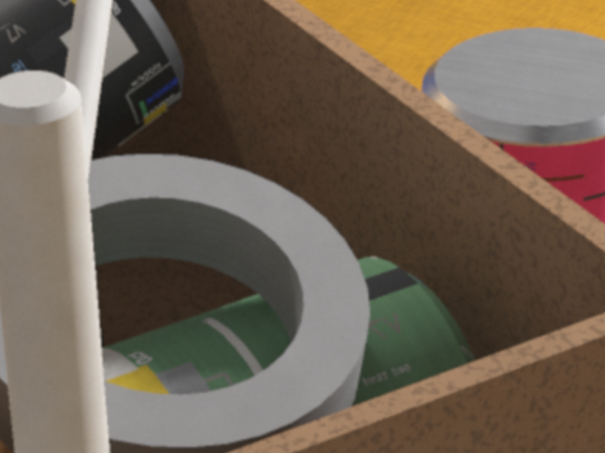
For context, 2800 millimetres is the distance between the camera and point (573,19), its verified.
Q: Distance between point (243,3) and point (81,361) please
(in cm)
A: Straight line: 49.5 centimetres.
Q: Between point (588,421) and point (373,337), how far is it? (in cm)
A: I get 8.7 centimetres.
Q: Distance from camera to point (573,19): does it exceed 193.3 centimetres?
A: Yep
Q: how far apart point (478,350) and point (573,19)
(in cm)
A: 200.8 centimetres
